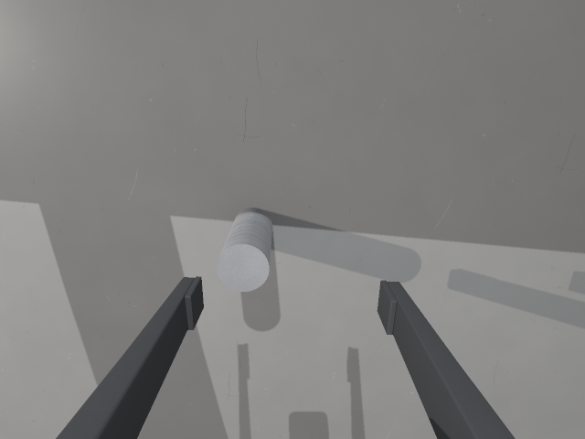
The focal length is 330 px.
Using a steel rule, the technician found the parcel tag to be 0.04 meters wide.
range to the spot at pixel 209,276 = 0.257 meters
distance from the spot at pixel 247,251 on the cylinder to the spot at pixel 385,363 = 0.185 meters
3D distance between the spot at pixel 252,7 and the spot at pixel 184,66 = 0.055 meters
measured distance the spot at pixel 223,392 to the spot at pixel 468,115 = 0.292 meters
